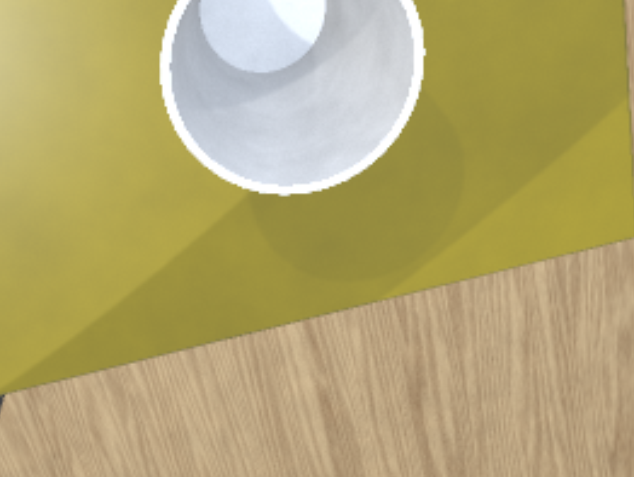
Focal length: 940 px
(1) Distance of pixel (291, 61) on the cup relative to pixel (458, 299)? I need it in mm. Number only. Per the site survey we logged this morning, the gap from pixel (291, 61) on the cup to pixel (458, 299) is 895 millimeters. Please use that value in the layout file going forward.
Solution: 895
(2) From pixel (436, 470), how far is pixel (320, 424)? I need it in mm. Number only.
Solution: 180
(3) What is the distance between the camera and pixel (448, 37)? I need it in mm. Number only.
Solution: 324
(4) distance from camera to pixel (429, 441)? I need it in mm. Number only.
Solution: 1263
